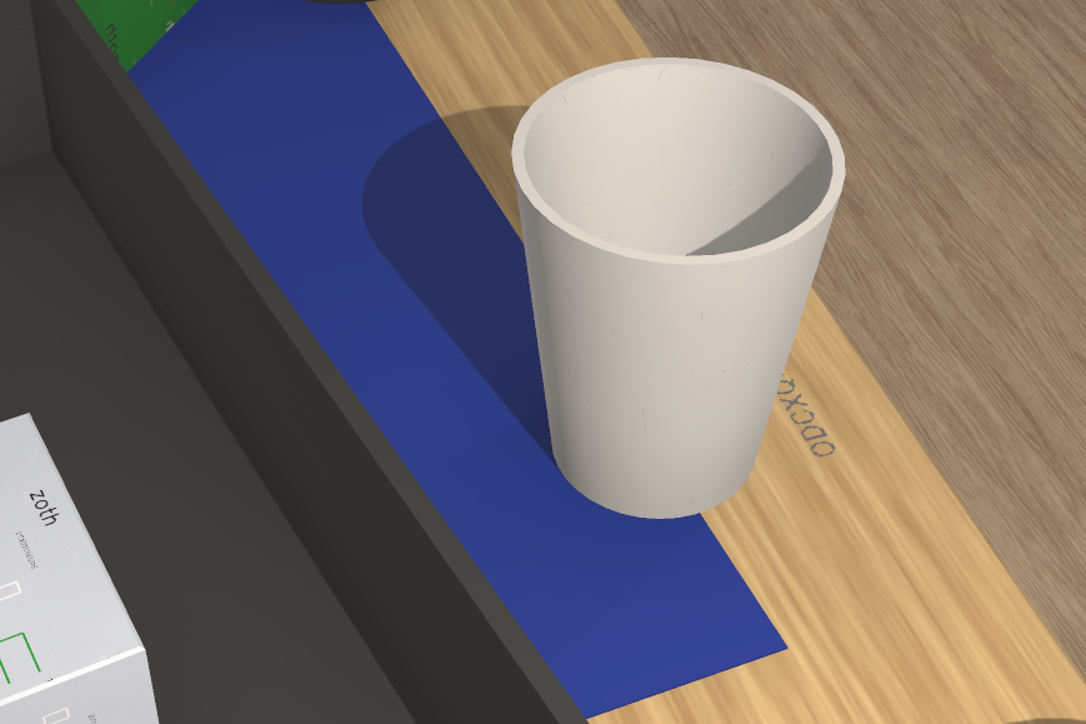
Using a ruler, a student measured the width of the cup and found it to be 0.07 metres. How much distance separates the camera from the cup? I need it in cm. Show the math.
Actual size: about 7.0 cm (your figure)
Edges: (532, 305), (817, 266)
Apparent size = sqrt((817 - 532)^2 + (305 - 266)^2) = 288 px
Focal length: about 2000 px
Distance = focal length * actual size / apparent size = 2000 * 7.0 / 288 = 48.6 cm
